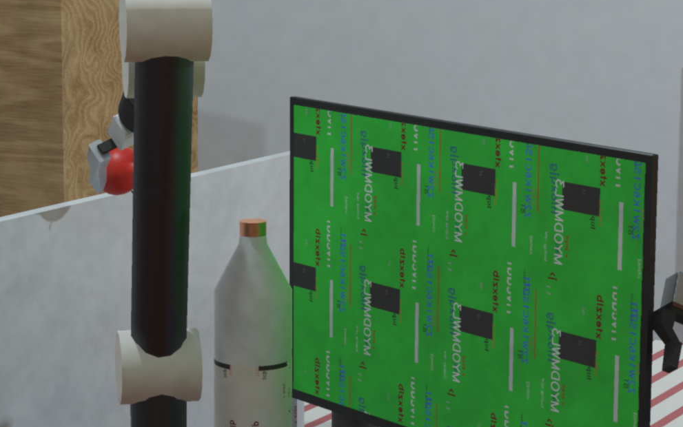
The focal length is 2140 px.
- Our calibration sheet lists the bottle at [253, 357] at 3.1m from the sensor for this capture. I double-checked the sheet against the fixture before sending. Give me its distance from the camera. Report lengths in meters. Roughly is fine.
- 3.1m
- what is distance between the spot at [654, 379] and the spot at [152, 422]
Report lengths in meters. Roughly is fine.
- ~1.2m
